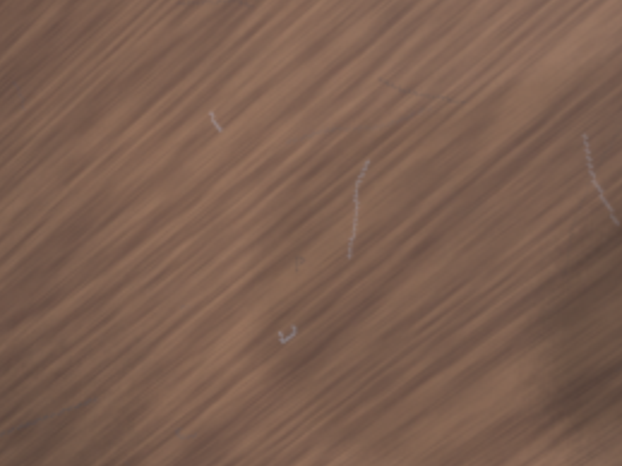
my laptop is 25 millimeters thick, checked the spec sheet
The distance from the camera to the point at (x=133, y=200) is 255 millimeters.
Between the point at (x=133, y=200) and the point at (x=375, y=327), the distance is 59 millimeters.
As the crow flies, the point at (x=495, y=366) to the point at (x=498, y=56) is 63 millimeters.
